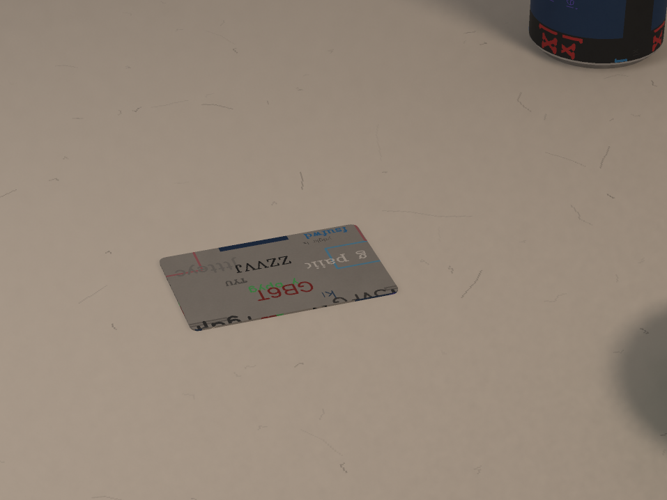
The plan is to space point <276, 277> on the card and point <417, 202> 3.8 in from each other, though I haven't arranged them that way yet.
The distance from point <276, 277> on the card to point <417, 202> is 3.3 in.
